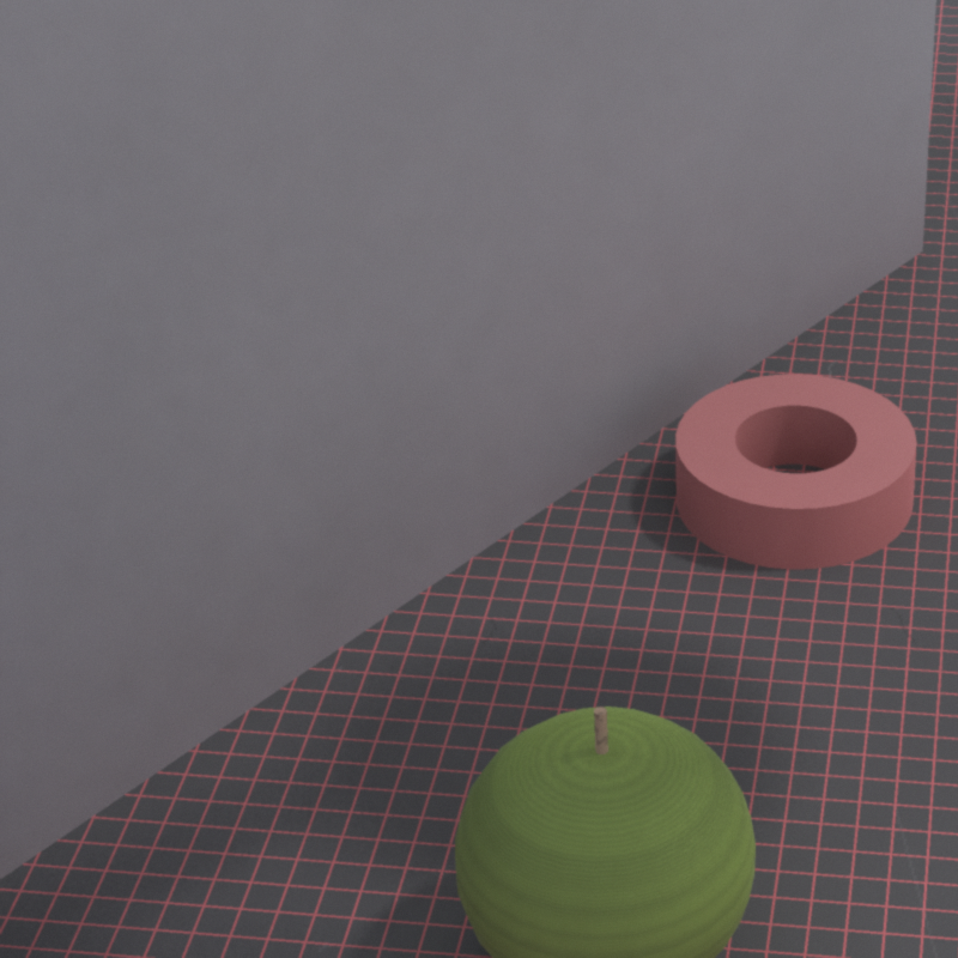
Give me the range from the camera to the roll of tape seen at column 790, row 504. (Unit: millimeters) 621
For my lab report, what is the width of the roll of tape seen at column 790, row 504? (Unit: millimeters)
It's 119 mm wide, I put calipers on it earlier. 119
